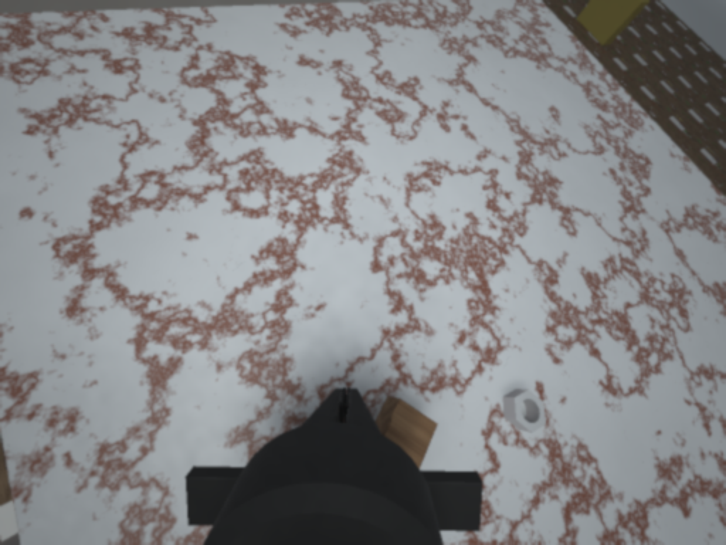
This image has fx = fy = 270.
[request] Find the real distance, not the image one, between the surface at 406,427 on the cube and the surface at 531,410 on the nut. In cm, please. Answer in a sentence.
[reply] The surface at 406,427 on the cube and the surface at 531,410 on the nut are 11.7 centimeters apart.
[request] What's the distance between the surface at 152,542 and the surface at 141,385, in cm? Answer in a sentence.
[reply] The vector from the surface at 152,542 to the surface at 141,385 has a length of 8.3 centimeters.
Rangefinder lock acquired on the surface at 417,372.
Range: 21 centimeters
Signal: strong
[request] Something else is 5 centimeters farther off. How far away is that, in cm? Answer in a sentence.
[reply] Going by the figure you gave, it's 26 centimeters.
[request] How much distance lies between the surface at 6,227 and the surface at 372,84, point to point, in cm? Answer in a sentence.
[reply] From the surface at 6,227 to the surface at 372,84 it is 33.8 centimeters.
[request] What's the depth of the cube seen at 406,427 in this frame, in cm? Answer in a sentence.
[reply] The camera sees the cube seen at 406,427 at a depth of 16.8 centimeters.
